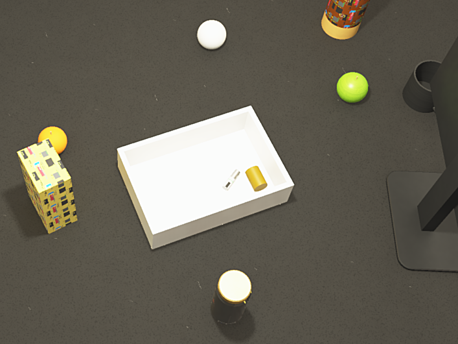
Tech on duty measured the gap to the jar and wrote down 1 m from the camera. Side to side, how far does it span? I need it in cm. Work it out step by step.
Distance = 100.0 cm (your figure)
Edges: (214, 292), (247, 302)
Span in pixels = √((247 - 214)² + (302 - 292)²) = 34 px
Focal length ≈ 720 px
Actual span = distance · span in pixels / focal length = 100.0 · 34 / 720 = 4.7 cm
